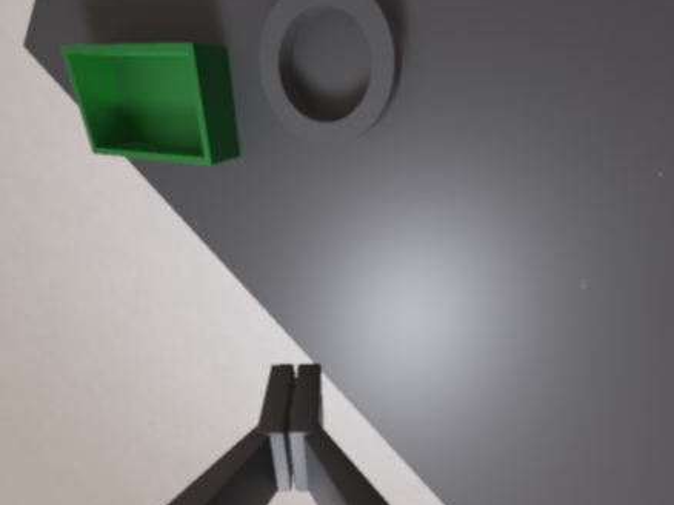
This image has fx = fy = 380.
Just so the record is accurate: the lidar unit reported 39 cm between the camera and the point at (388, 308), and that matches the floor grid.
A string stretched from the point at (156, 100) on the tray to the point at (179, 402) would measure 211 cm.
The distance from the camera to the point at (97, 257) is 184 cm.
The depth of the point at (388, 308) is 39 cm.
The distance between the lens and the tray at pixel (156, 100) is 39 cm.
